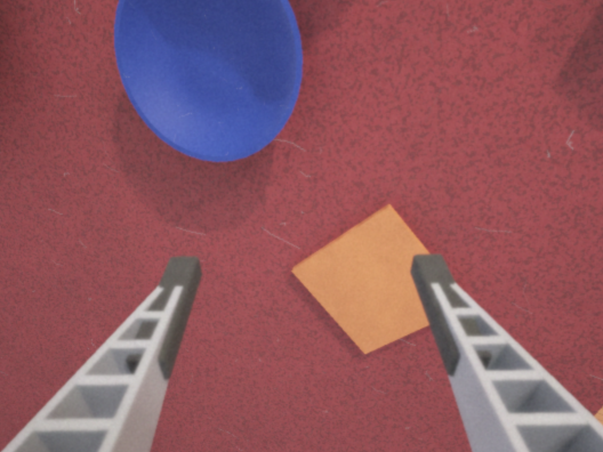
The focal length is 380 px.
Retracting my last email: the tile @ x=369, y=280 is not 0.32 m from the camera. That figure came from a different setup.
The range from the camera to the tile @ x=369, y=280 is 0.235 m.
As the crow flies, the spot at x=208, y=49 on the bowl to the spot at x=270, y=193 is 0.087 m.
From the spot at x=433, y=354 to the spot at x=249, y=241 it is 0.142 m.
